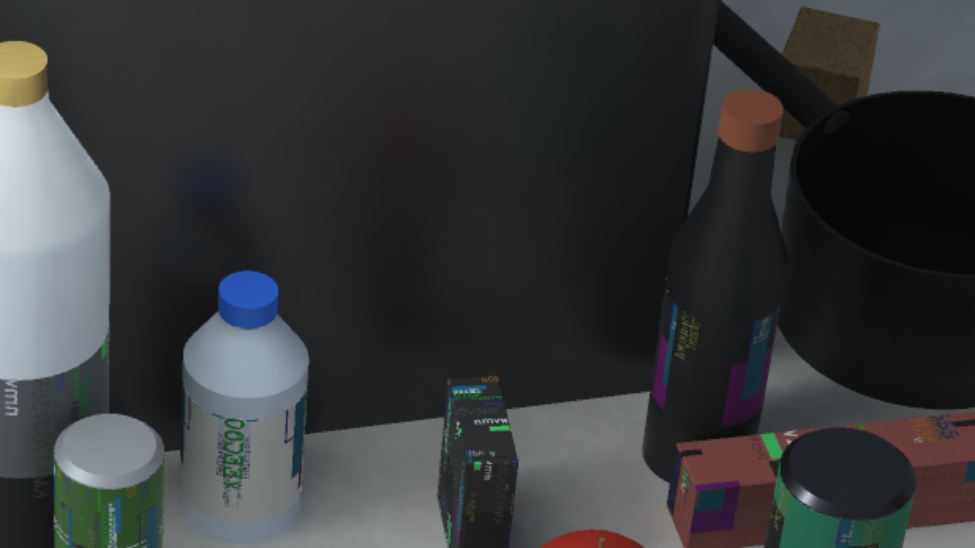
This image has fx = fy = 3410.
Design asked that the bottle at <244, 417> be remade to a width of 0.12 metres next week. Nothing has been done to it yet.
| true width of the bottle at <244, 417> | 0.06 metres |
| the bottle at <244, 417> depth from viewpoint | 1.72 metres |
